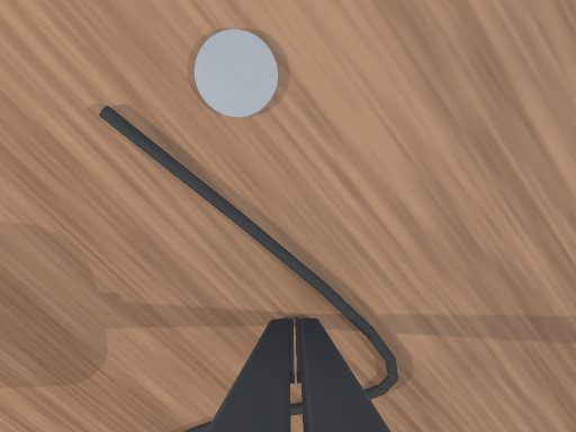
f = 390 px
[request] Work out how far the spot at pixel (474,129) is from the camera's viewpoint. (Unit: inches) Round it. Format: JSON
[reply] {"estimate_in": 5}
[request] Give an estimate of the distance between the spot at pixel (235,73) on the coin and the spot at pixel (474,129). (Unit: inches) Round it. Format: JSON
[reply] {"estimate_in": 3}
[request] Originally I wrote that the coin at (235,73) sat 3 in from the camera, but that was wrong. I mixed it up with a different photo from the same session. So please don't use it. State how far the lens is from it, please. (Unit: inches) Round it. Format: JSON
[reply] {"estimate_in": 4}
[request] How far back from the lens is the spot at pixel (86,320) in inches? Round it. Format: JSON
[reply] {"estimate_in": 6}
